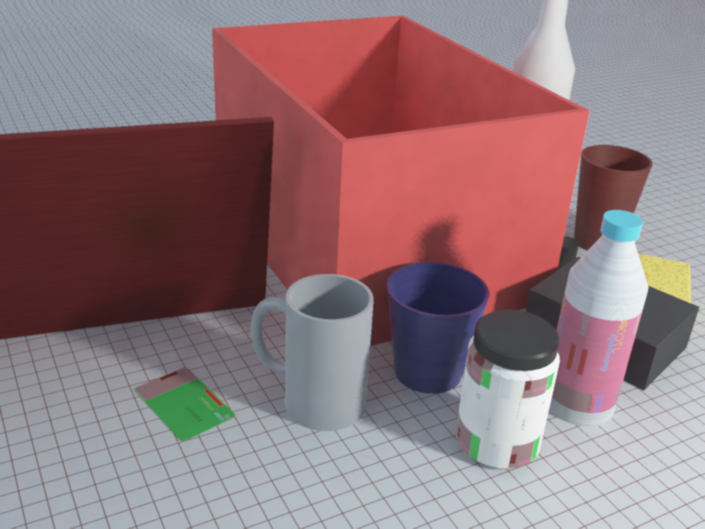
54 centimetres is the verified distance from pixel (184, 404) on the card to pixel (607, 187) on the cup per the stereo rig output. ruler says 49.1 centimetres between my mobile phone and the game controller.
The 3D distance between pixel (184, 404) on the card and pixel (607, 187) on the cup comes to 54 centimetres.
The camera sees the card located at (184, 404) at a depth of 71.2 centimetres.
